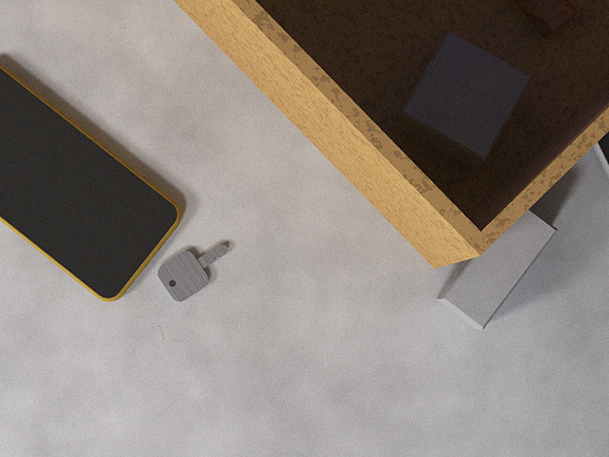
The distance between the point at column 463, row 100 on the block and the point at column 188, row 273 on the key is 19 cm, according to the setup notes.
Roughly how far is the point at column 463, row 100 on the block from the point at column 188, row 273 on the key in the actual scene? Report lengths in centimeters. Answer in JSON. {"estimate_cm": 19}
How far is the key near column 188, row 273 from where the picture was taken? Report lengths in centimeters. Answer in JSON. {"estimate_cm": 82.4}
